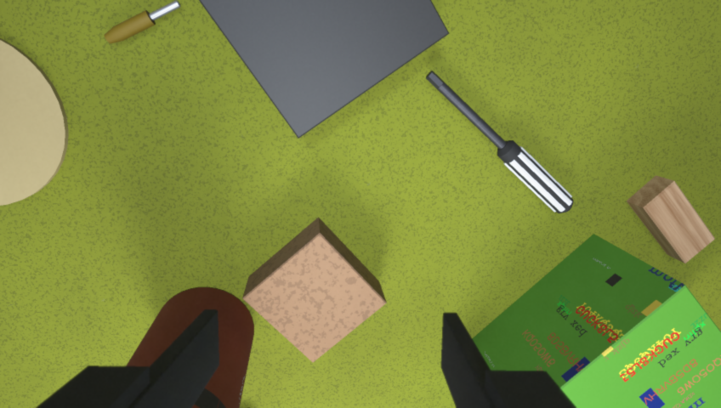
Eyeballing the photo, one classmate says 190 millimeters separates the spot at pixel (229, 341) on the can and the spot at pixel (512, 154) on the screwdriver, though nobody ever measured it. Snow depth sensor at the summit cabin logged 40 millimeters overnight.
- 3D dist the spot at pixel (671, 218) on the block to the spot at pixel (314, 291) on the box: 251 millimeters
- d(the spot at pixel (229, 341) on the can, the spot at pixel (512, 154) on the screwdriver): 209 millimeters
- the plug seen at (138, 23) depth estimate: 248 millimeters
